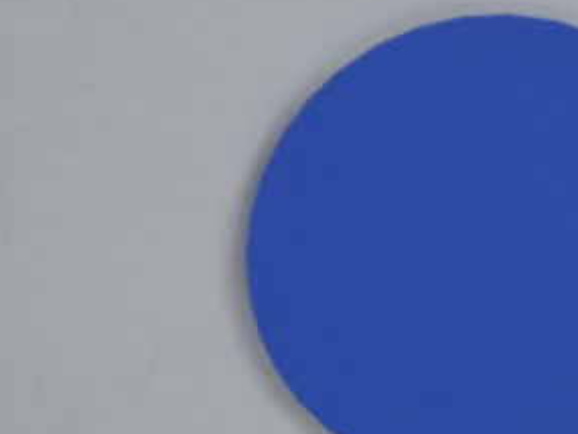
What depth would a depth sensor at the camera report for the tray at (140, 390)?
It's about 0.183 m away.

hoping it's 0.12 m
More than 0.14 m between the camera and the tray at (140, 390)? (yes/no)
Yes

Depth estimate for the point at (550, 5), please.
Roughly 0.163 m.

